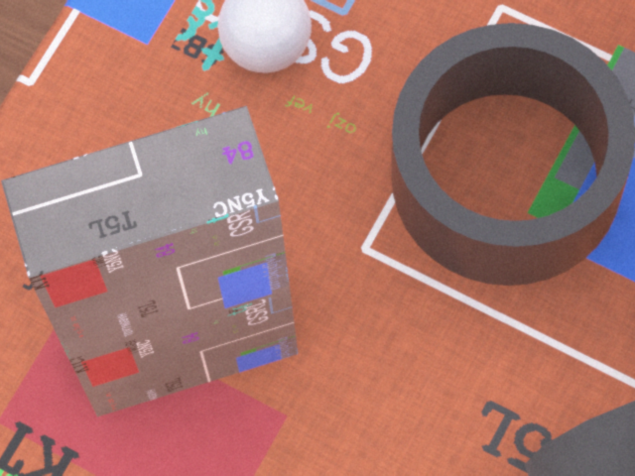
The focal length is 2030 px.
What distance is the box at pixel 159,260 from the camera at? ~68.7 centimetres
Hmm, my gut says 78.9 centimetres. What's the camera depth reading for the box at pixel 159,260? ~68.7 centimetres
